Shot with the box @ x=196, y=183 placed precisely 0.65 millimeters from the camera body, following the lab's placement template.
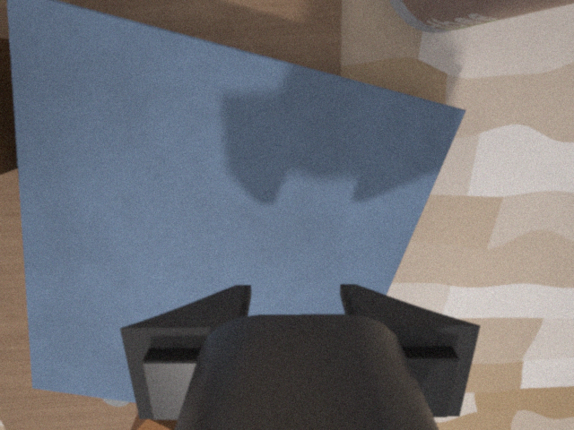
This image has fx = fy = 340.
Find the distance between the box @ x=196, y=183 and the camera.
That 0.65 millimeters doesn't fit this picture. I'd estimate 171 millimeters.
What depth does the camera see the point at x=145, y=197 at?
173 millimeters
